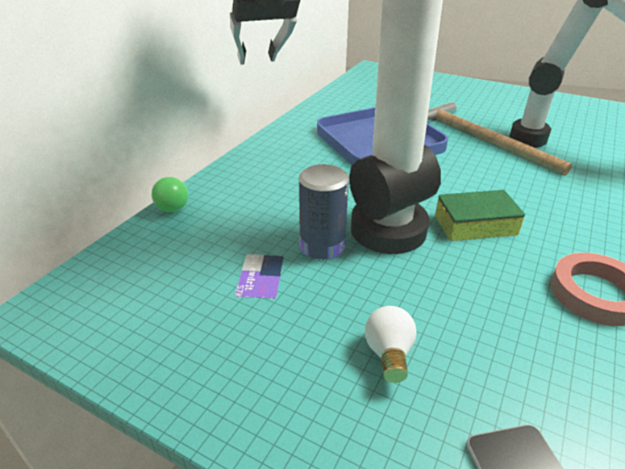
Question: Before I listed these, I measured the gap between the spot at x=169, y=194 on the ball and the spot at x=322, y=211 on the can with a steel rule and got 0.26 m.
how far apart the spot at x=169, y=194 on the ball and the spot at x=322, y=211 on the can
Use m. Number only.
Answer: 0.26

